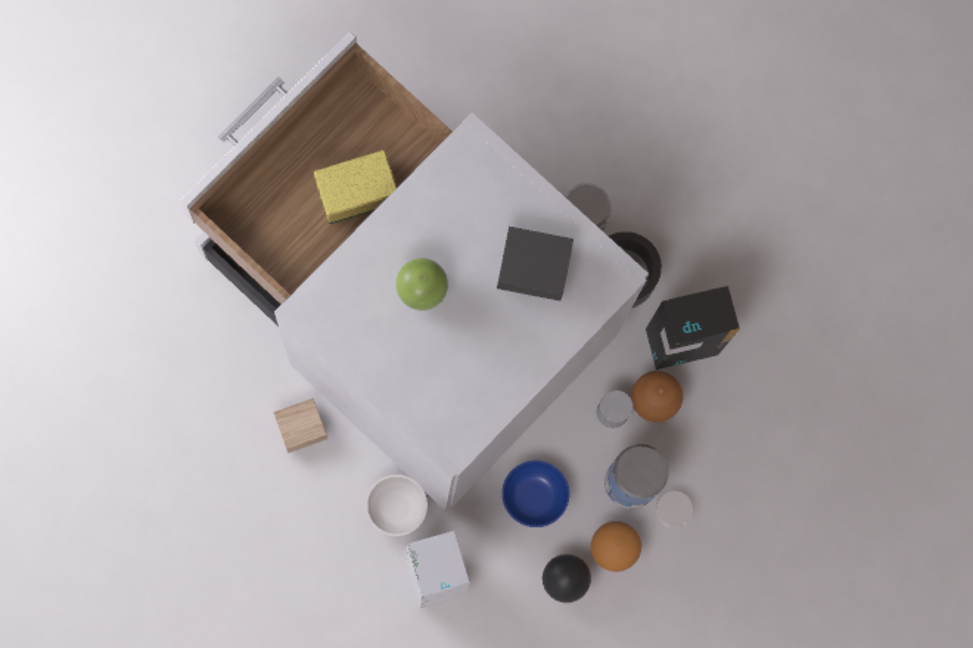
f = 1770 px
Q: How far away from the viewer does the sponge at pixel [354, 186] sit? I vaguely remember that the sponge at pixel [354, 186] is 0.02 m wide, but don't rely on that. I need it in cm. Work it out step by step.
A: Real span ≈ 9.6 cm
Edge pixels: (320, 198), (392, 176)
Span in the image = √((392 − 320)² + (198 − 176)²) = 75 px
Distance = focal length × real span ÷ span in the image = 1770 × 9.6 ÷ 75 = 226.6 cm
